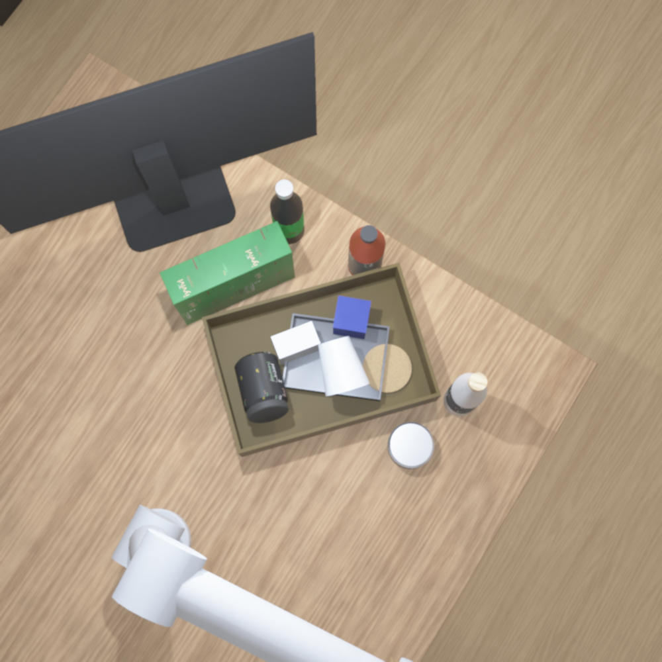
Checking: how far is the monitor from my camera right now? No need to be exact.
About 1.6 m

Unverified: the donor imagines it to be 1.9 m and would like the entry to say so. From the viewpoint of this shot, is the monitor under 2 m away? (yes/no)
Yes

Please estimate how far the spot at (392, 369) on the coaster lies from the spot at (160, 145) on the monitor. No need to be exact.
About 0.6 m

